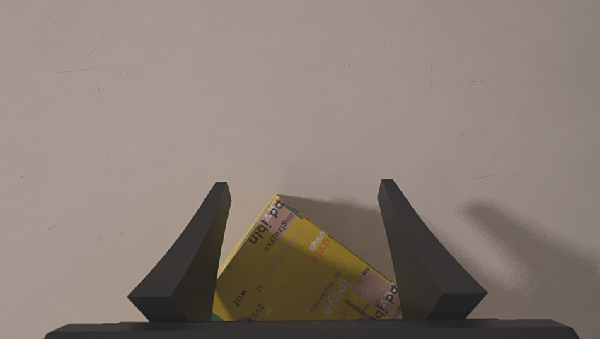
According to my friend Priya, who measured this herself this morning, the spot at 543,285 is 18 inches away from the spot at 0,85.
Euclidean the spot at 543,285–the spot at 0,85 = 18 inches
